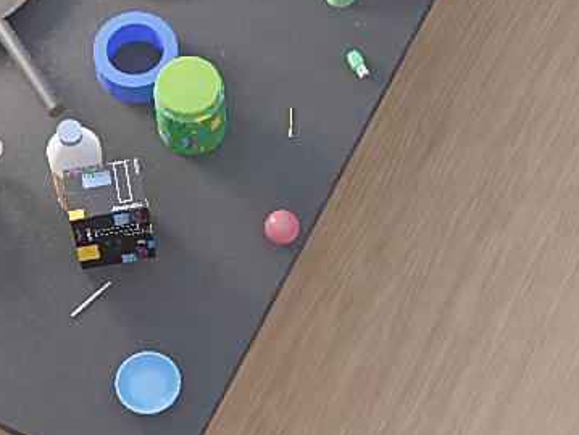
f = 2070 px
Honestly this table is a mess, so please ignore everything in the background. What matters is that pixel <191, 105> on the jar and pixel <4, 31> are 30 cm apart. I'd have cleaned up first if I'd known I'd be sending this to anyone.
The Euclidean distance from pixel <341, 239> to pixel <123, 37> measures 78 cm.
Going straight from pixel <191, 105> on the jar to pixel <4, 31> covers 30 cm.
